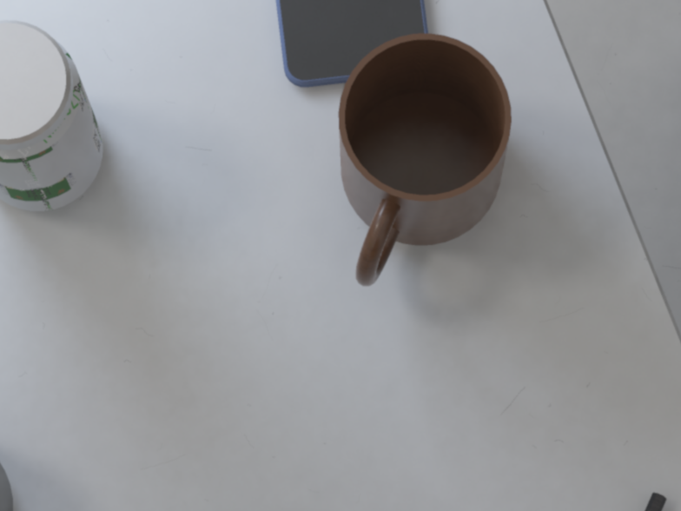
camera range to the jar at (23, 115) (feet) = 4.3
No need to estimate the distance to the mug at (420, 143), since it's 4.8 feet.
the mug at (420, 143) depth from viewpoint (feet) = 4.8
